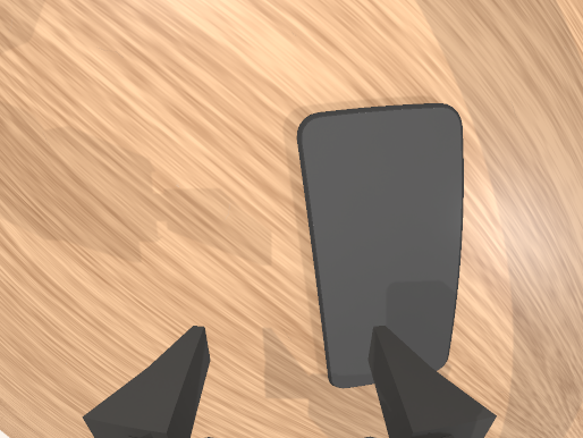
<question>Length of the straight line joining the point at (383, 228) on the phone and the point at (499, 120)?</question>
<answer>About 0.079 m</answer>
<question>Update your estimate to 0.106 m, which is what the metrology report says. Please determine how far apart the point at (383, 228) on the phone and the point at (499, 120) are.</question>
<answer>0.106 m</answer>
